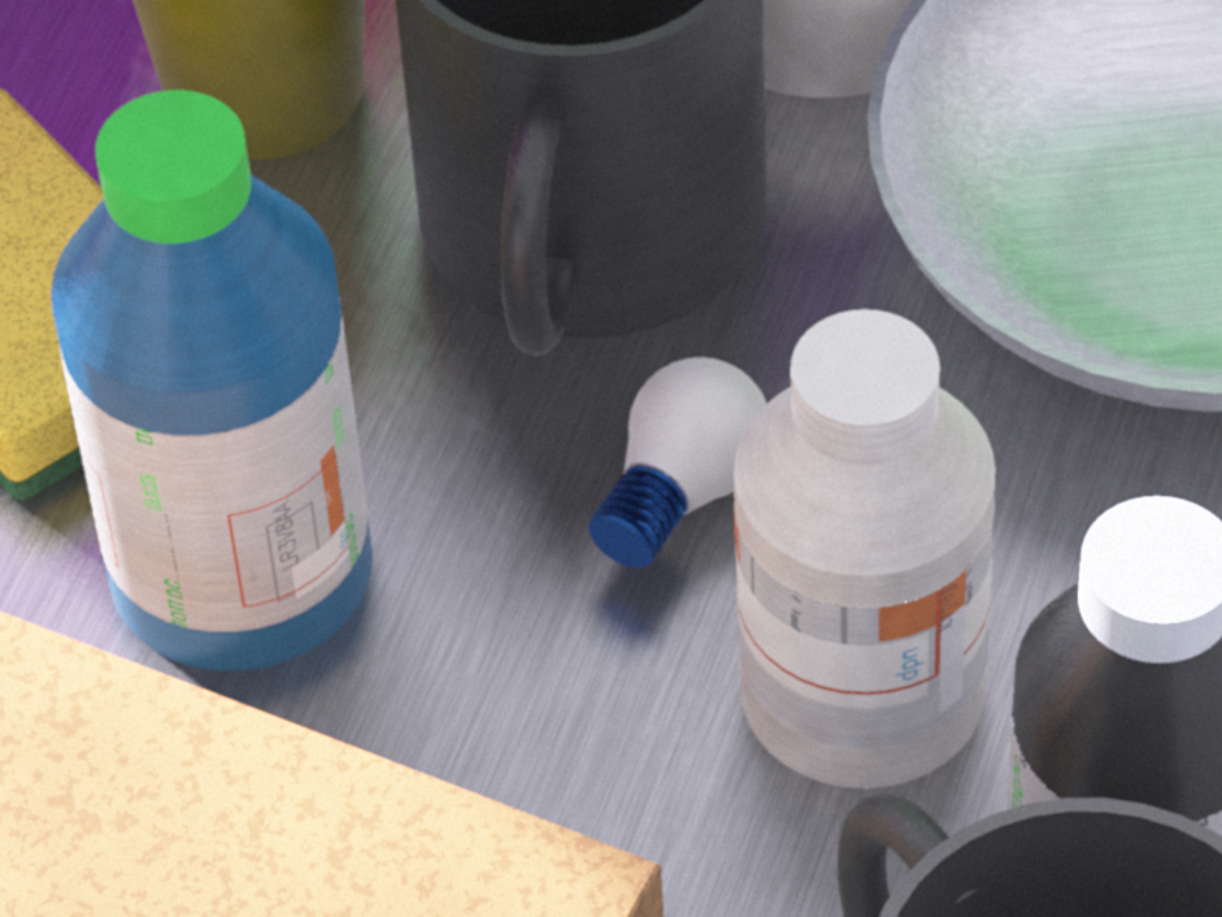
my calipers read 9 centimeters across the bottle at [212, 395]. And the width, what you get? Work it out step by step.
Physical span ≈ 9.0 cm (as stated)
No estimate is needed, so the answer is 9.0 cm.
